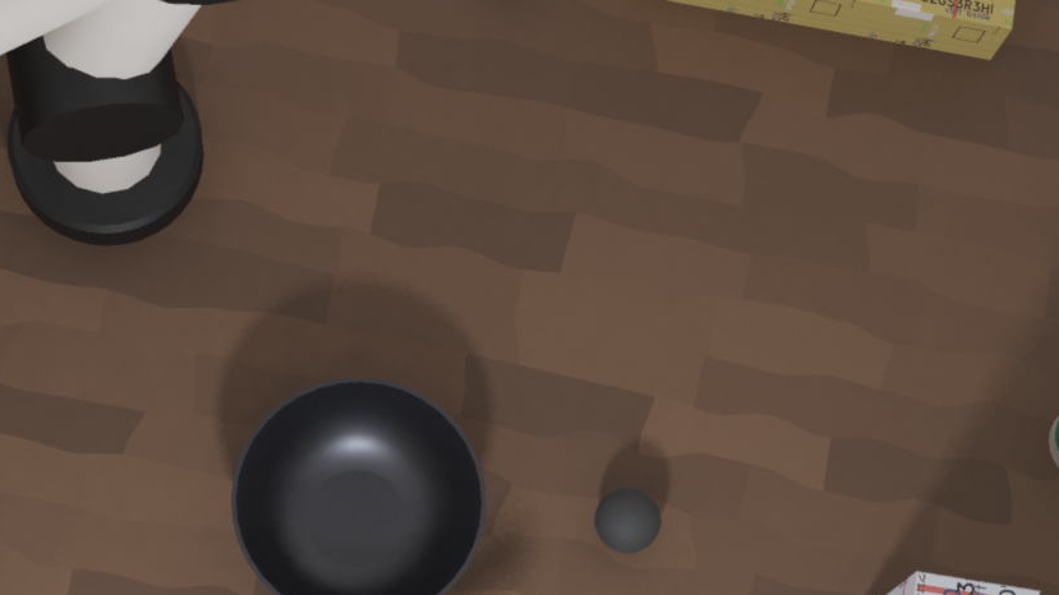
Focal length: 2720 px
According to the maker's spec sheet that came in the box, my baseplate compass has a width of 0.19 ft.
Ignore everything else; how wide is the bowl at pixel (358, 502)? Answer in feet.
Probably around 0.5 ft.
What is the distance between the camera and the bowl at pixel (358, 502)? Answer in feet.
5.7 ft or so.
